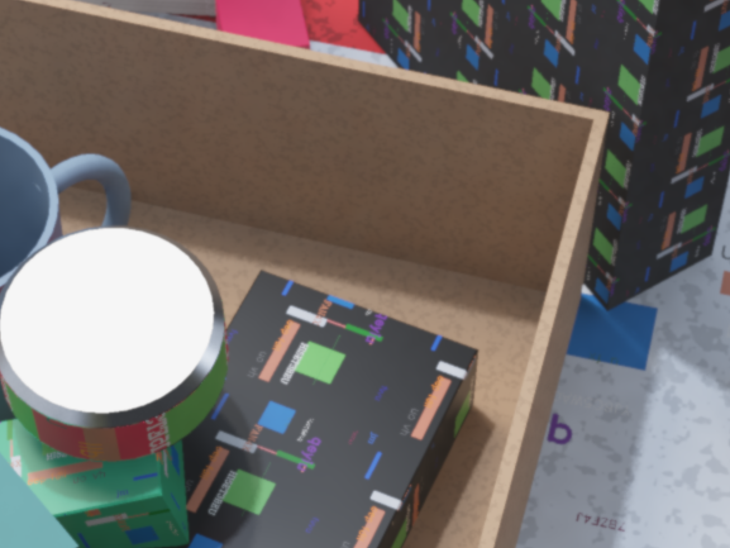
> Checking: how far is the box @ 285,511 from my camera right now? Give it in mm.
899 millimeters
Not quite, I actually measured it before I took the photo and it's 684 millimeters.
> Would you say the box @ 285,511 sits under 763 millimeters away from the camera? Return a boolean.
true
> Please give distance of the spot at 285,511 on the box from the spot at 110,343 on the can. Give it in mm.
76 millimeters
